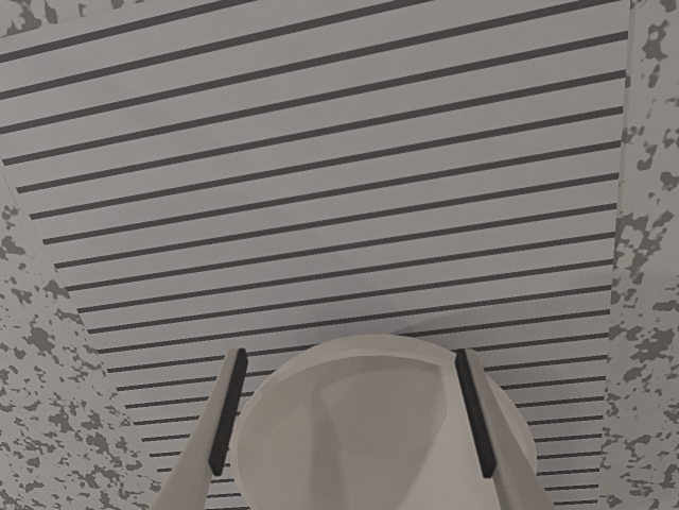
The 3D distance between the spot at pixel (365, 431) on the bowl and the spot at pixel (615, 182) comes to 0.15 metres.
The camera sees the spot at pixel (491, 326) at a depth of 0.177 metres.
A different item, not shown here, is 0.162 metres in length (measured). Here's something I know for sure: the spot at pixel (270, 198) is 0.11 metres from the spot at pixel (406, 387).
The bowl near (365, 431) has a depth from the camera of 0.214 metres.
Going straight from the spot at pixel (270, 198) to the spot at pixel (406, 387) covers 0.11 metres.
